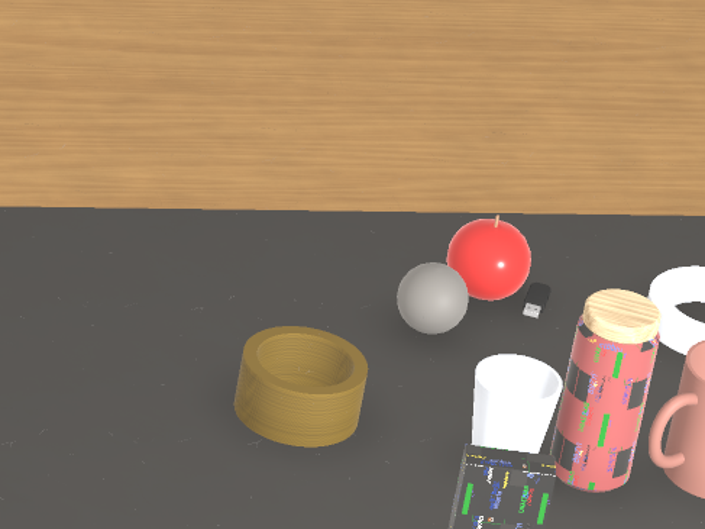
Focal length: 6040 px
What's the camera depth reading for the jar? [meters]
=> Maybe 4.6 m.
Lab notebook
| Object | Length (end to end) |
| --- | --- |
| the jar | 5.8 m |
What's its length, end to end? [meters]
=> It looks closer to 0.16 m, so I'd double-check that 5.8 m.
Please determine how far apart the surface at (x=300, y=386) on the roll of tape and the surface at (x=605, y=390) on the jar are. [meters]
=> Roughly 0.23 m.
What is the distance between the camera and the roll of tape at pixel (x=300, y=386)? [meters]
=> Roughly 4.61 m.
